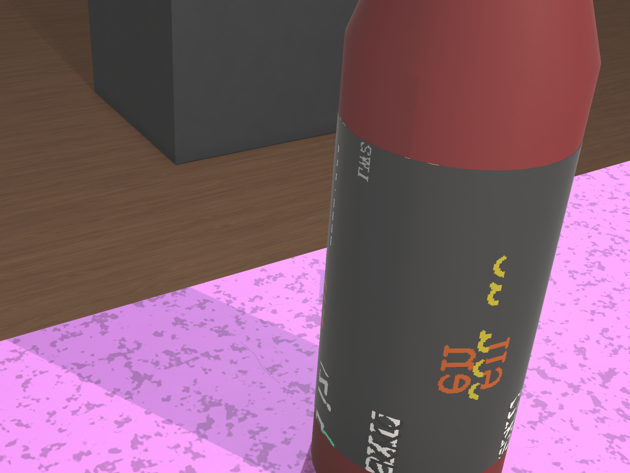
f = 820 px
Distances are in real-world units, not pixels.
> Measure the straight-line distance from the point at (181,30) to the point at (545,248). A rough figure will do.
In the real scene, the point at (181,30) and the point at (545,248) are separated by 189 centimeters, point to point.
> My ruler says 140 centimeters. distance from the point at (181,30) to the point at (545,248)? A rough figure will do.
A straight line from the point at (181,30) to the point at (545,248) would be 140 centimeters long.
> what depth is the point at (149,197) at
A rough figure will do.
Seen from the camera, the point at (149,197) lies at a depth of 144 centimeters.
